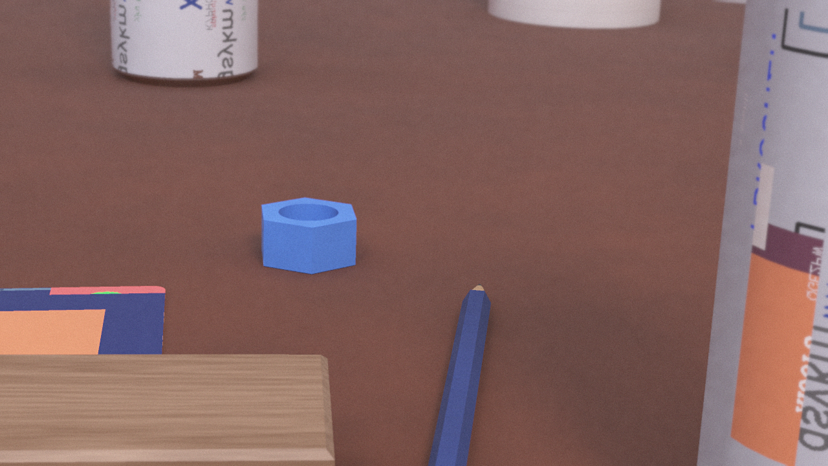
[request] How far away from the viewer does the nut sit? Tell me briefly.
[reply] The camera depth at the nut is 38 centimeters.
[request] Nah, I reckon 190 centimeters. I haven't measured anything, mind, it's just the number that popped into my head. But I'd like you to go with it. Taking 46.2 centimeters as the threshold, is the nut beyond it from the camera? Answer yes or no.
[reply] No.
